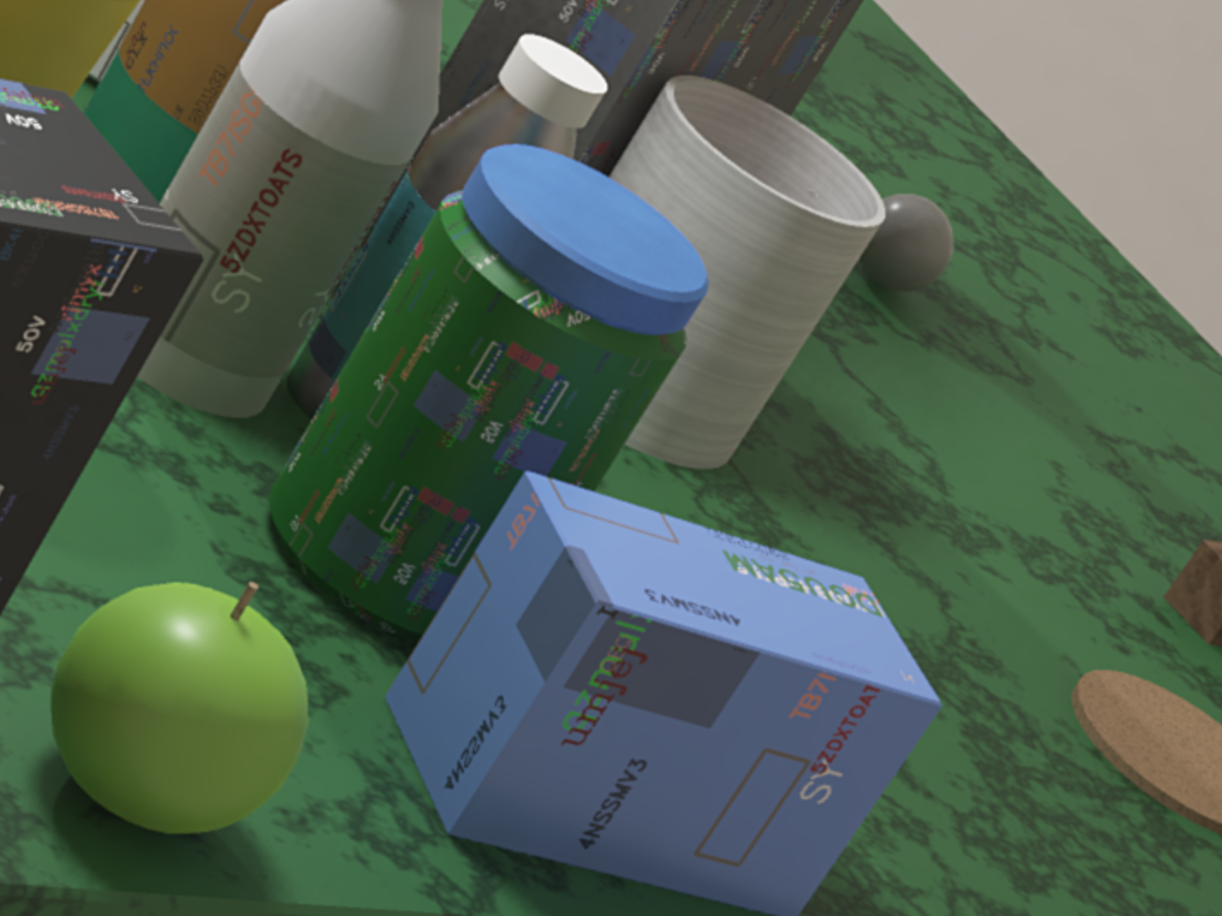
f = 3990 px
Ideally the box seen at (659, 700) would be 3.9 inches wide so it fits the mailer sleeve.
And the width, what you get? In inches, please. 5.3 inches
